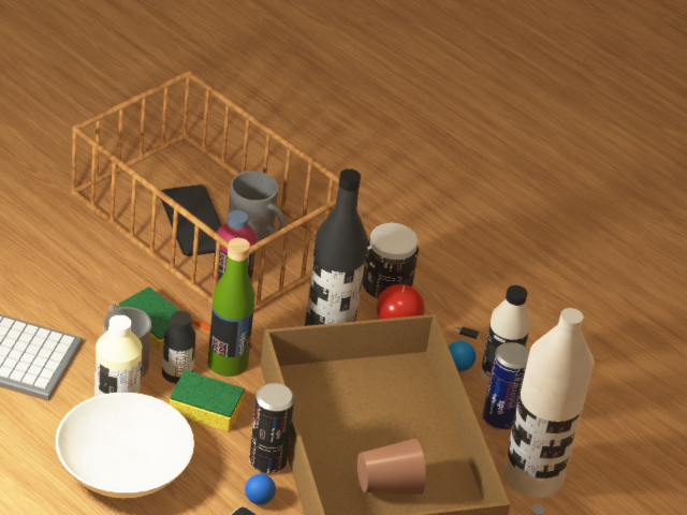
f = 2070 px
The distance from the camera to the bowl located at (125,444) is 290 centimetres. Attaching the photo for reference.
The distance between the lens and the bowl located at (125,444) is 290 centimetres.
